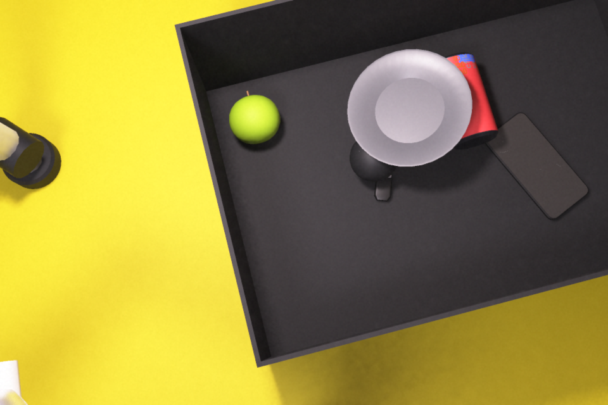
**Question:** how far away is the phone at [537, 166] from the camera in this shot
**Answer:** 1010 millimeters

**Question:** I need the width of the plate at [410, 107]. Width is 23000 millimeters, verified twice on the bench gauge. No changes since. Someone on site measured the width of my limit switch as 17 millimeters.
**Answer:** 23000 millimeters can't be right. It looks like about 162 millimeters.

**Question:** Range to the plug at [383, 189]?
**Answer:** 1003 millimeters

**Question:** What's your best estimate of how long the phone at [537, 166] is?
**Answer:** 150 millimeters

